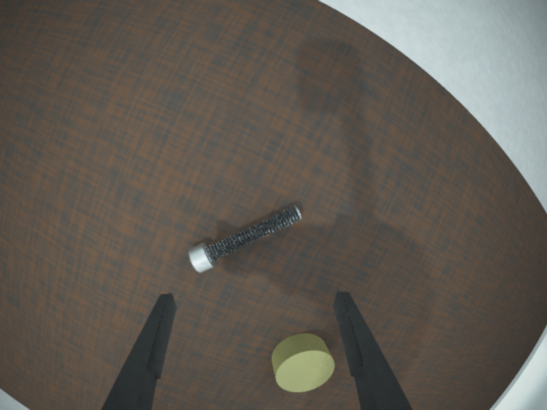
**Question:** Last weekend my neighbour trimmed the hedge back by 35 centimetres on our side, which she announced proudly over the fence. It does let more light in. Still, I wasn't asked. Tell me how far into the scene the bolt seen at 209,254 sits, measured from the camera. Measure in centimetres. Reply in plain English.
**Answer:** Approximately 17.6 centimetres.

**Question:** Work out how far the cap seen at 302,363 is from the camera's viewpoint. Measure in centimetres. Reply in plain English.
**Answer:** The camera is 19.1 centimetres from the cap seen at 302,363.

